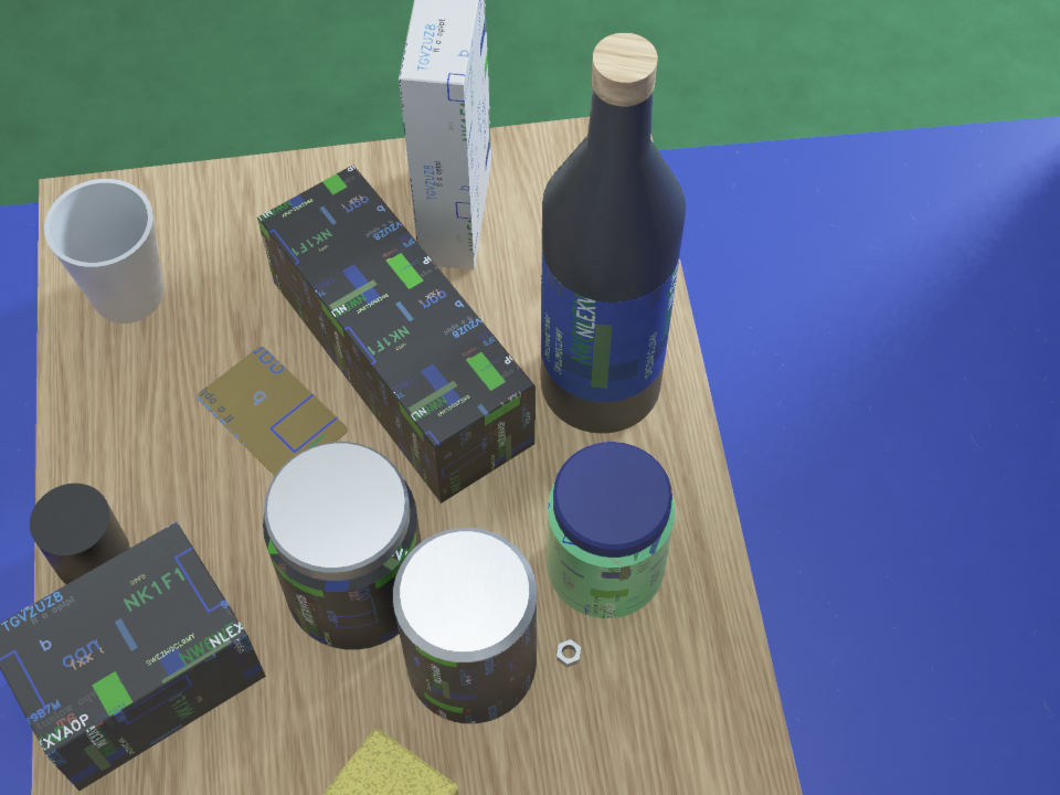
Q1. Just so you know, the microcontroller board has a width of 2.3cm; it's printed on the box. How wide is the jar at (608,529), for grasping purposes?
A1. 6.7cm

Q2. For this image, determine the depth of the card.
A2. 97.9cm

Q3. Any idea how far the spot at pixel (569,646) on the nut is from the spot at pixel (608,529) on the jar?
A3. 10.3cm

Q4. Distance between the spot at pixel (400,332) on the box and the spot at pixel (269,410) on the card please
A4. 11.4cm

